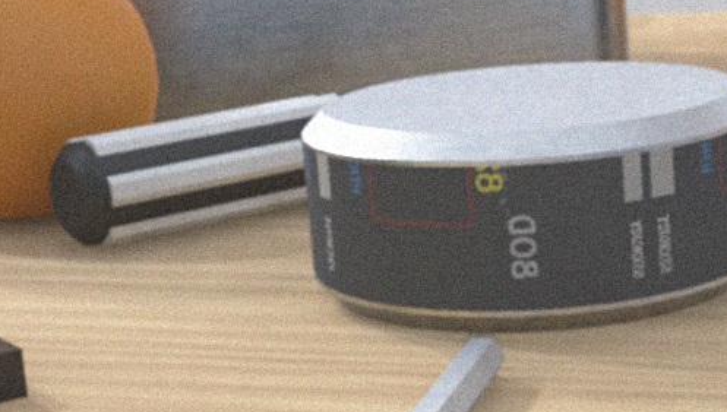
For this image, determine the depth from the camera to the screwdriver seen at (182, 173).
About 41.4 centimeters
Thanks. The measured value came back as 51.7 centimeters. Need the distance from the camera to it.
51.7 centimeters
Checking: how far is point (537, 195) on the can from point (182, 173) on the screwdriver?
About 14.9 centimeters
